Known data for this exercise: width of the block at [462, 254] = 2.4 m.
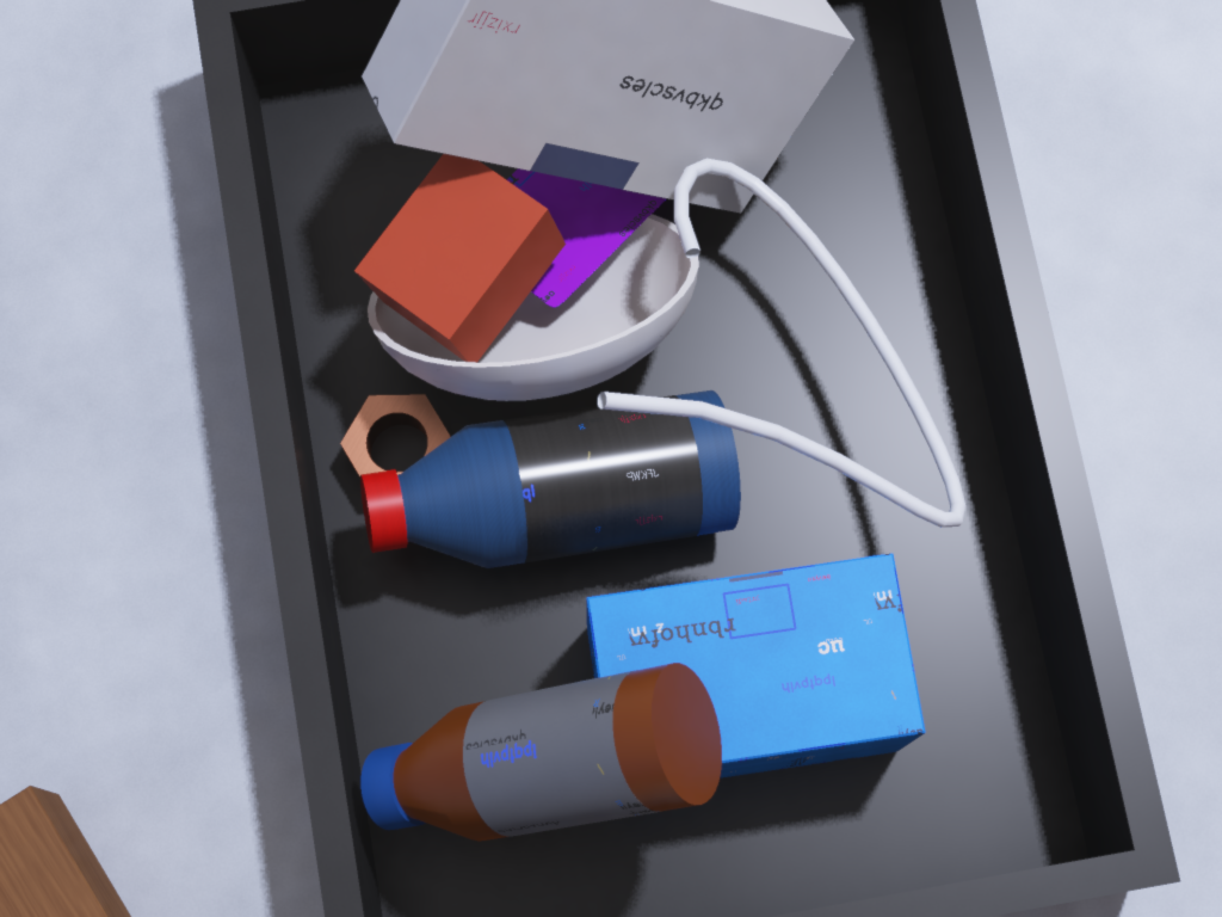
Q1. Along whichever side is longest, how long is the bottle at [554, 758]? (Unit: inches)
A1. 5.2 inches

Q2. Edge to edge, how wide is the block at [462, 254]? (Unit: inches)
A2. It looks closer to 2.4 inches, so I'd double-check that 2.4 m.

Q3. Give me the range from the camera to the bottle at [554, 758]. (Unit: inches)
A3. 28.6 inches

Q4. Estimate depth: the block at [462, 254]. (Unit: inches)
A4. 31.2 inches

